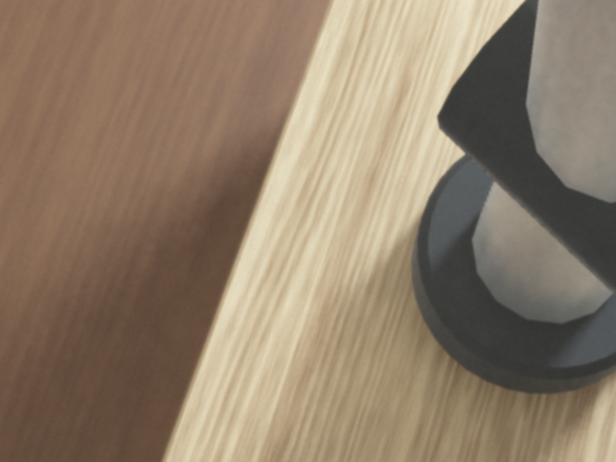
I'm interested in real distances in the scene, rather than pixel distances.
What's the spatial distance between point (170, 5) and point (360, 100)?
93.1 cm.

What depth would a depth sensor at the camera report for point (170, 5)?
157.8 cm.

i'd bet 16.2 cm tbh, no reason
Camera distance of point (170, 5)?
157.8 cm.

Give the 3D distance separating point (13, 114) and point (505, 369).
101.1 cm.

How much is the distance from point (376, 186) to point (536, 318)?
9.6 cm.

